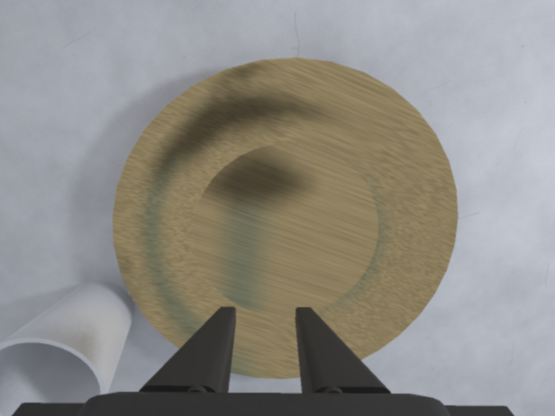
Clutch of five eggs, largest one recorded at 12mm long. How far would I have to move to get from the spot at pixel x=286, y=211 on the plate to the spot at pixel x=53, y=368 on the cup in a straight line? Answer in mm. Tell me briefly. About 195mm.
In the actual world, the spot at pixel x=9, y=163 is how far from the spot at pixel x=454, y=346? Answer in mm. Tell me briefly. About 380mm apart.
